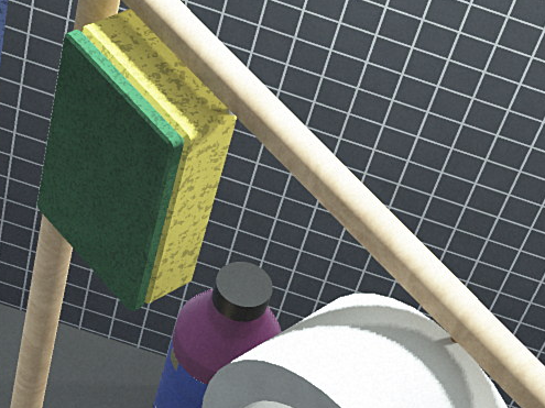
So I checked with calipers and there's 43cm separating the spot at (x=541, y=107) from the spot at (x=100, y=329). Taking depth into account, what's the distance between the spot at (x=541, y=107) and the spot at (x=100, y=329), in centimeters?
43cm
